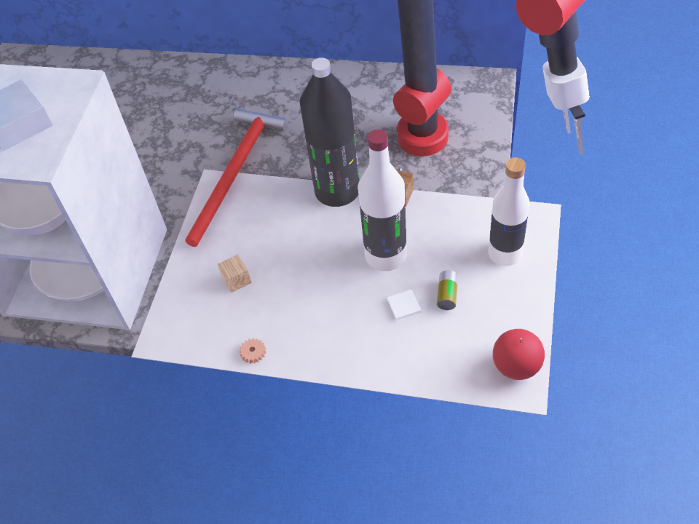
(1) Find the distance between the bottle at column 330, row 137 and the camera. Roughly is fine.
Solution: Somewhere near 1.5 m.
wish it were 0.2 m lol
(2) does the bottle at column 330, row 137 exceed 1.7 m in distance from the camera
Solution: no
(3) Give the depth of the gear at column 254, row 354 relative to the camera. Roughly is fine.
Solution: The camera is 1.4 m from the gear at column 254, row 354.
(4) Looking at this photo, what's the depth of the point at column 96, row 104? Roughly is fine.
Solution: Approximately 1.3 m.
